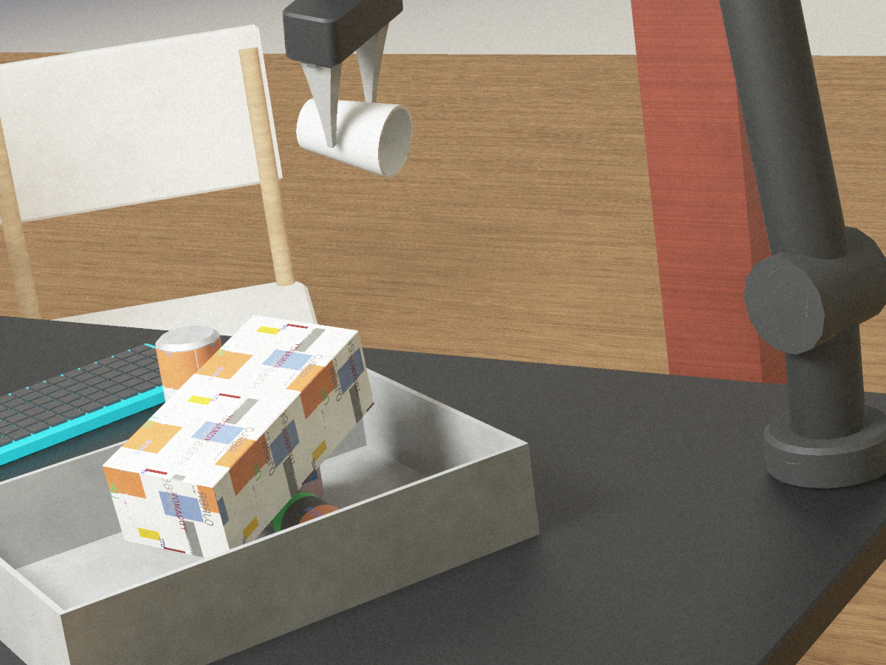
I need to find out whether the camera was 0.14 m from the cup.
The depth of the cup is 2.01 m.
